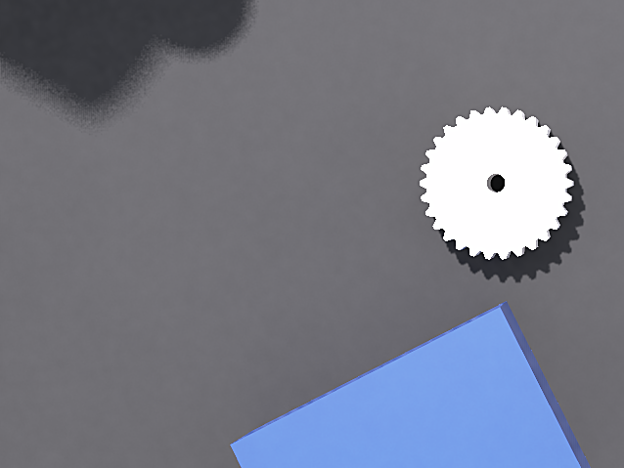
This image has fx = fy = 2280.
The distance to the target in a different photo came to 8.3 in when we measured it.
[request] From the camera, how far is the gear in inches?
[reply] about 27.1 in
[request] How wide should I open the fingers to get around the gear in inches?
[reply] about 1.8 in
